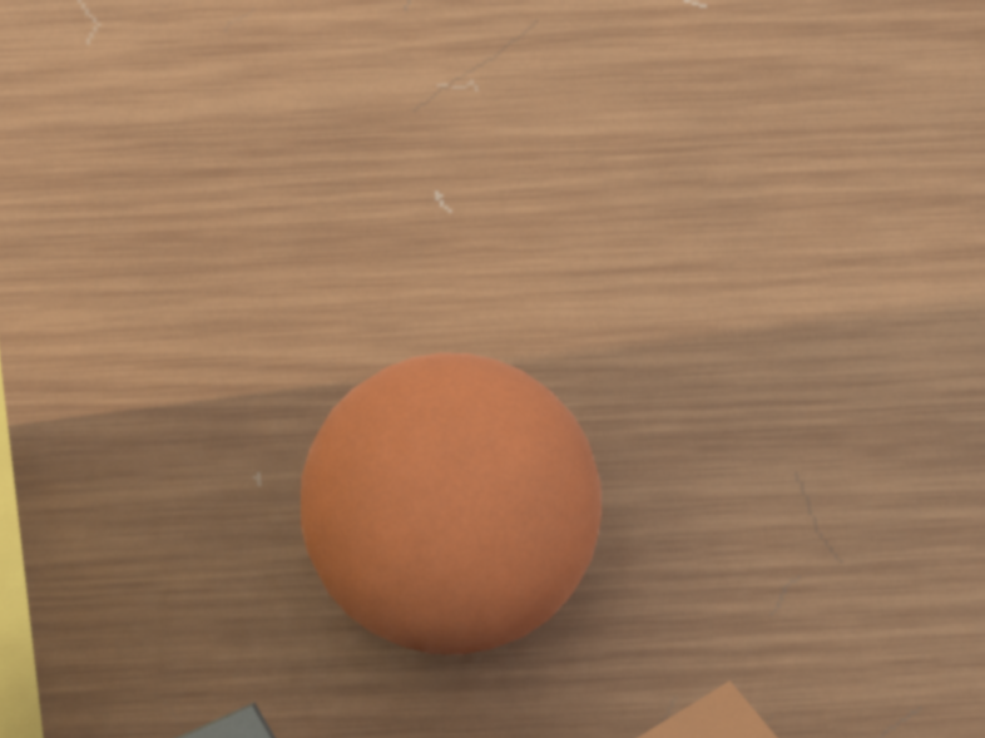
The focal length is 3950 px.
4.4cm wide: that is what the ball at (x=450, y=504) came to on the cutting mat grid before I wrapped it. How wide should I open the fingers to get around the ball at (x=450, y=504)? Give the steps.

Physical span ≈ 4.4 cm, as given
No estimate is needed, so the answer is 4.4 cm.
